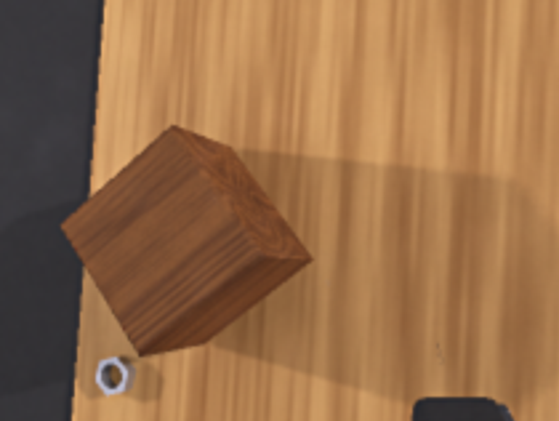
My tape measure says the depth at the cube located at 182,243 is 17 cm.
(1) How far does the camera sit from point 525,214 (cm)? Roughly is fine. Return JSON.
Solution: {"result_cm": 18}
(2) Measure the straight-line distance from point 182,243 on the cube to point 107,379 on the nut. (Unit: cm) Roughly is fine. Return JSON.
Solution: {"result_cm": 7}
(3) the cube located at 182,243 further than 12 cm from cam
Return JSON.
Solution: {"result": true}
